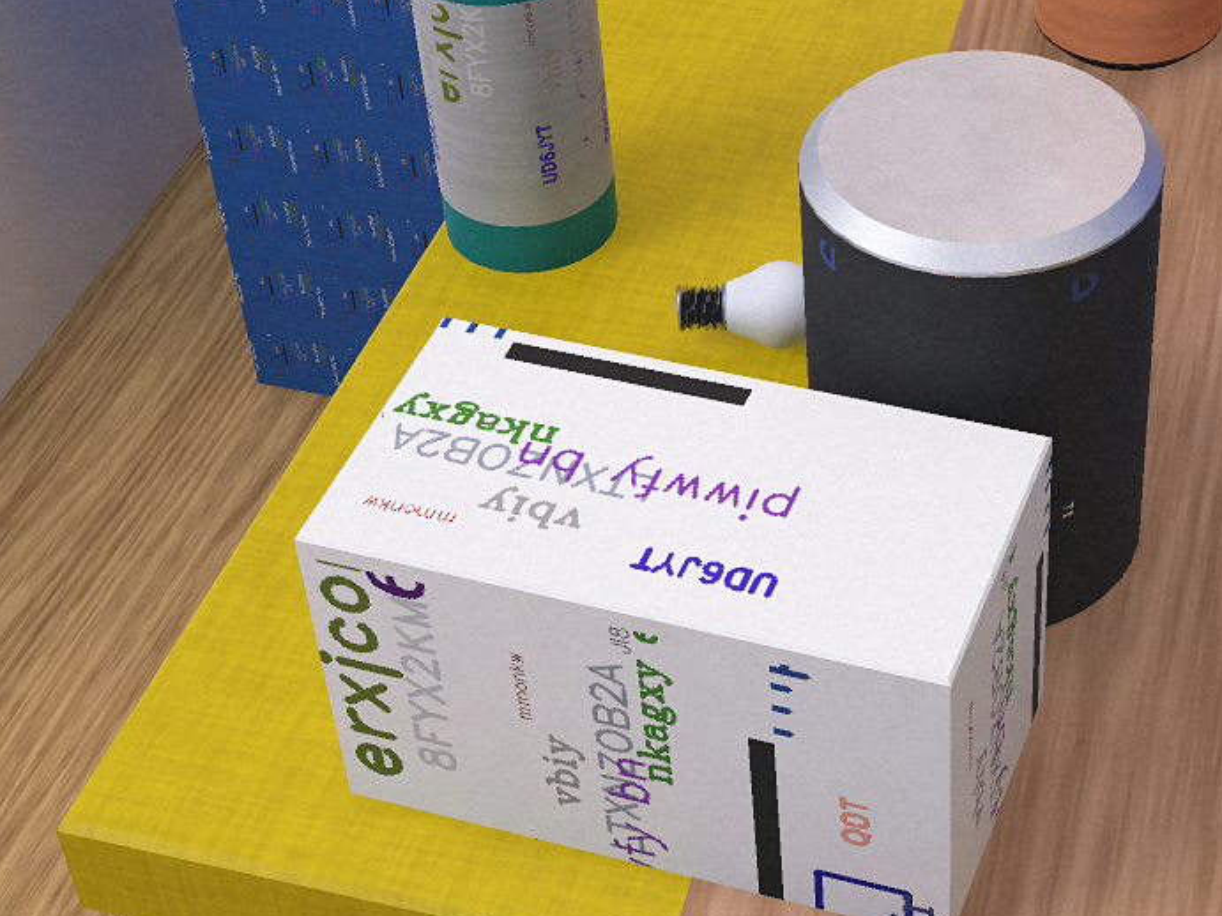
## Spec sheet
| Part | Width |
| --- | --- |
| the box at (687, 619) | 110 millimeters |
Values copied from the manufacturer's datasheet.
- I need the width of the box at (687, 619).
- 110 millimeters
